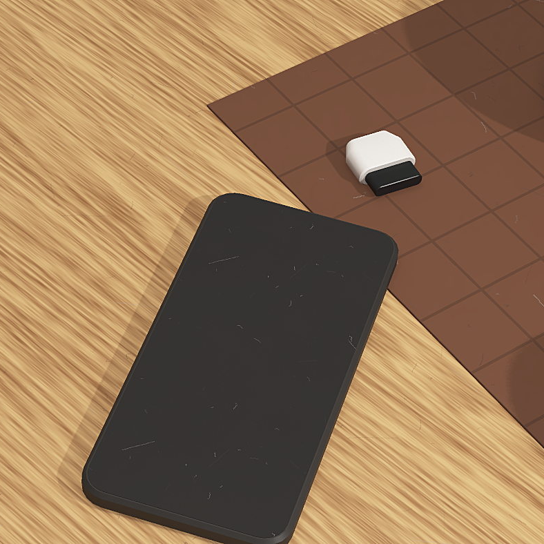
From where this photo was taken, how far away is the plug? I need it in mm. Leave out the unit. 894
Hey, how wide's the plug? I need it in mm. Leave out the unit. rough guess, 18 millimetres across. 25
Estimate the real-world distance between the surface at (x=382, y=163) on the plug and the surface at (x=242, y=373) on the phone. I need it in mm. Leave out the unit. 124
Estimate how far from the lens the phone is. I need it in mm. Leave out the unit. 816
